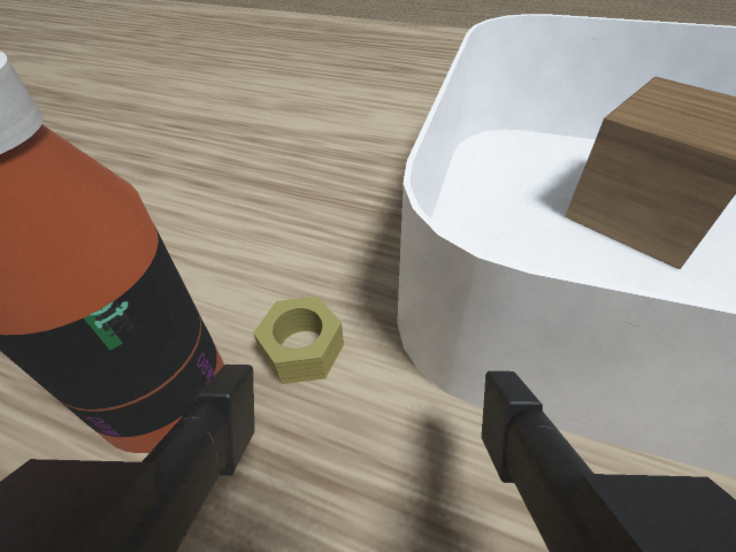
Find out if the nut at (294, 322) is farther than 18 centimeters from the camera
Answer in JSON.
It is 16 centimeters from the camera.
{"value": false}
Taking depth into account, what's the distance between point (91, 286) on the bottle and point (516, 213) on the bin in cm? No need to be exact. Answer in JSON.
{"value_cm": 18}
